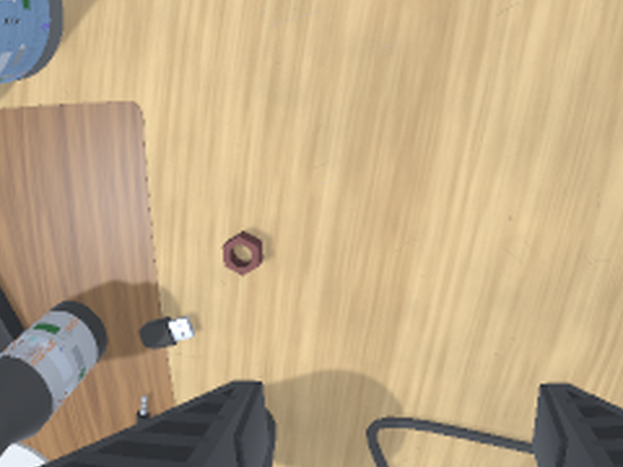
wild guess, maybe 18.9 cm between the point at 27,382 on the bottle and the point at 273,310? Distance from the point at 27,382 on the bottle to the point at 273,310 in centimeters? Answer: 14
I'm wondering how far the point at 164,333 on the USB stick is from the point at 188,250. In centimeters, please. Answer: 5
